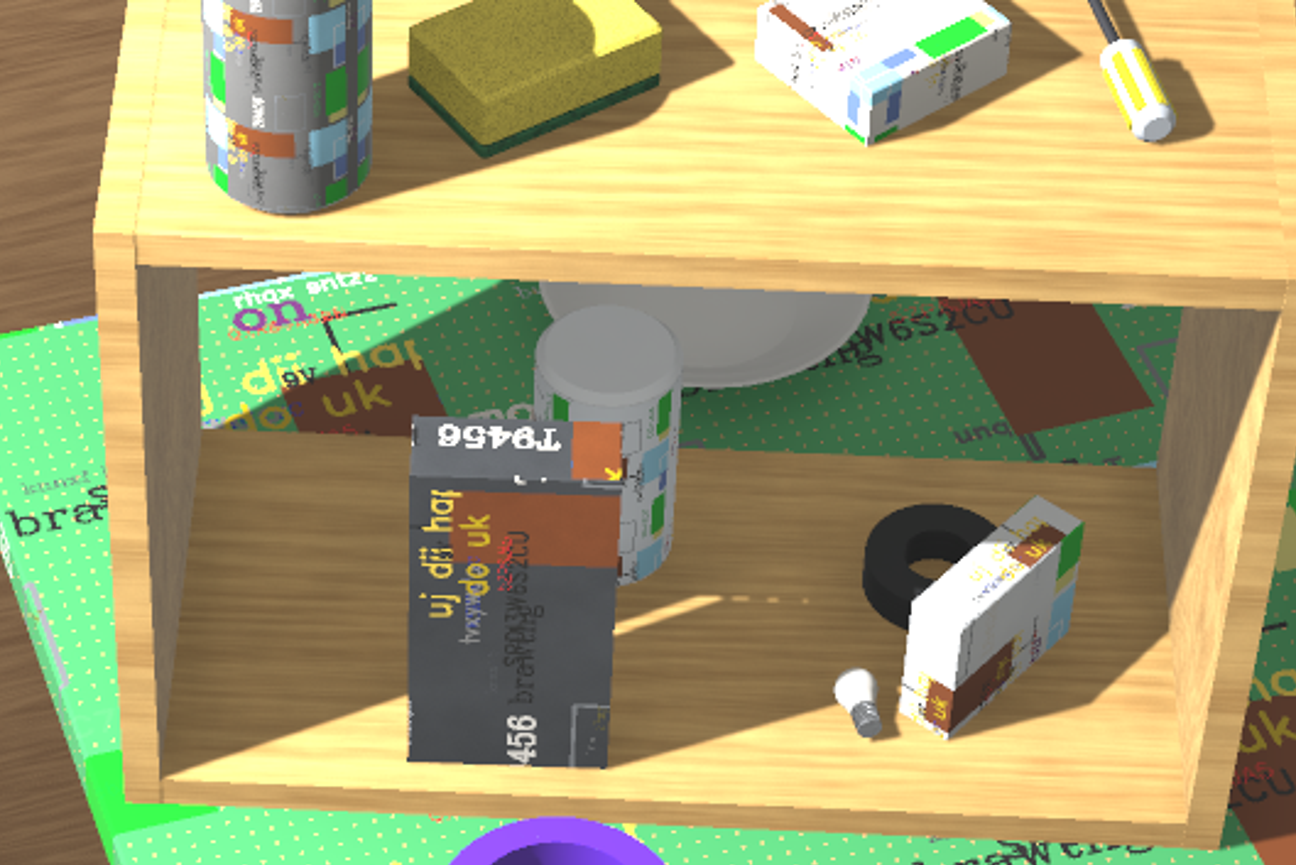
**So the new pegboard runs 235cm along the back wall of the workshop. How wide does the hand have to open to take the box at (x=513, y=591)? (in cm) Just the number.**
9

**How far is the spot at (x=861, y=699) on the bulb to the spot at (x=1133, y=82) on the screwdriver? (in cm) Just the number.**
34

